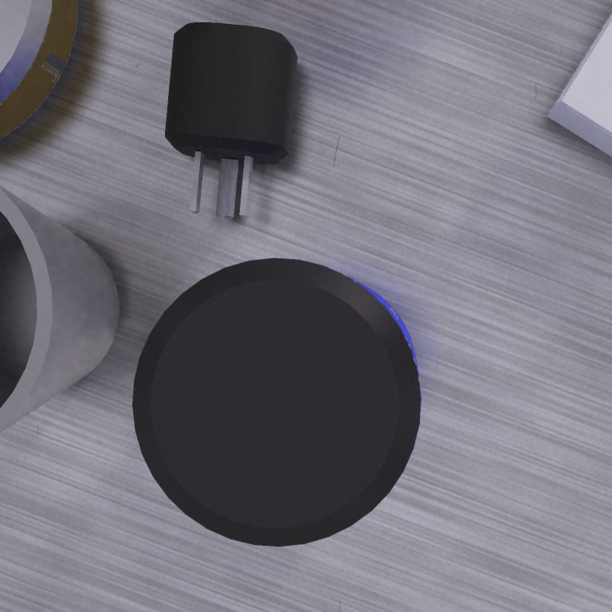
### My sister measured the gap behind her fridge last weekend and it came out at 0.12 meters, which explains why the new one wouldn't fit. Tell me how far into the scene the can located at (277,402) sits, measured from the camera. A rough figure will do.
0.26 meters

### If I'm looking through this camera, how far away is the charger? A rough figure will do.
0.35 meters

